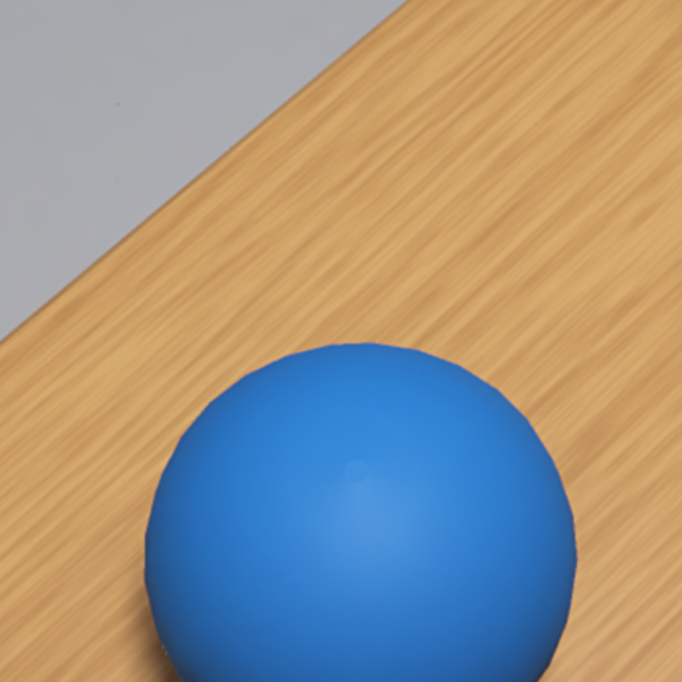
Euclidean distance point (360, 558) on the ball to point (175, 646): 3.6 cm
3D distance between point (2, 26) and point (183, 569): 106.6 cm
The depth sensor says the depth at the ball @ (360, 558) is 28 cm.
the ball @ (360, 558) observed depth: 28 cm
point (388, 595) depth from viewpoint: 28 cm
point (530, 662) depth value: 29.6 cm
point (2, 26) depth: 130.6 cm
